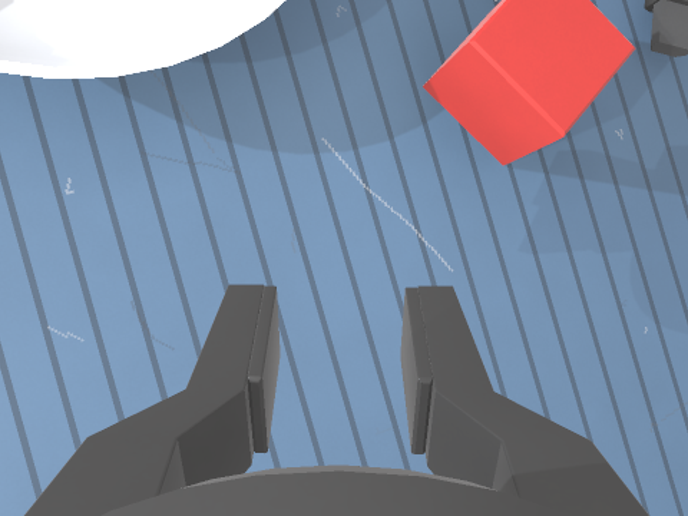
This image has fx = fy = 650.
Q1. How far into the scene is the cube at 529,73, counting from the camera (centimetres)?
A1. 18

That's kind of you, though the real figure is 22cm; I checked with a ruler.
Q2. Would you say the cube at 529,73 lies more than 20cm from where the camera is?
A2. yes

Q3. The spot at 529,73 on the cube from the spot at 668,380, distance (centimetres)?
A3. 15

